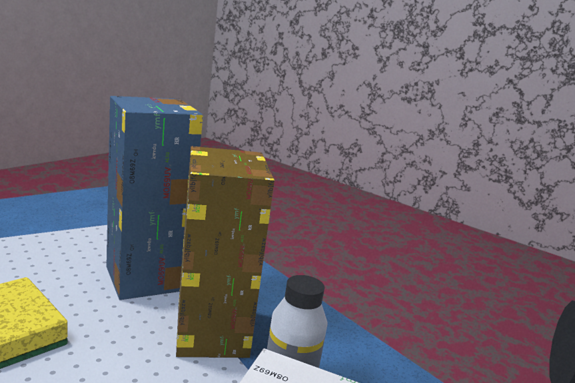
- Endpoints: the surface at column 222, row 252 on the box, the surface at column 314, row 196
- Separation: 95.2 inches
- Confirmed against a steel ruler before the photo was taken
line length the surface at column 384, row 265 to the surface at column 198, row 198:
71.9 inches
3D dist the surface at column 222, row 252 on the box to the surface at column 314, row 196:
95.2 inches
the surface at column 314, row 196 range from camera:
107.7 inches
